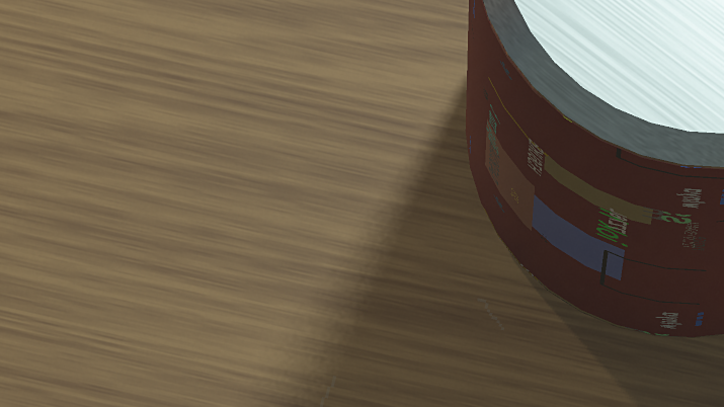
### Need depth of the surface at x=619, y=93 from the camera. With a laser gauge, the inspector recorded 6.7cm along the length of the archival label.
Approximately 75.2cm.

